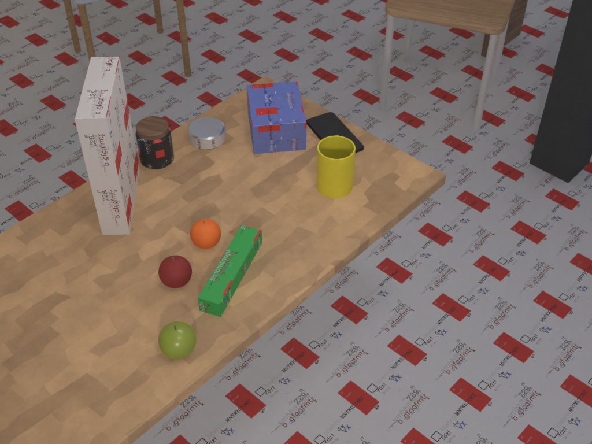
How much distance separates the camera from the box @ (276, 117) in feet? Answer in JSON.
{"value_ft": 5.8}
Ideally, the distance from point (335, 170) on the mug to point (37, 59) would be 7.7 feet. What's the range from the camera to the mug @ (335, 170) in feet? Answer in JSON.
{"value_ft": 5.4}
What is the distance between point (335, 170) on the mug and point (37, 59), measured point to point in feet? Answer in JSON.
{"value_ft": 7.6}
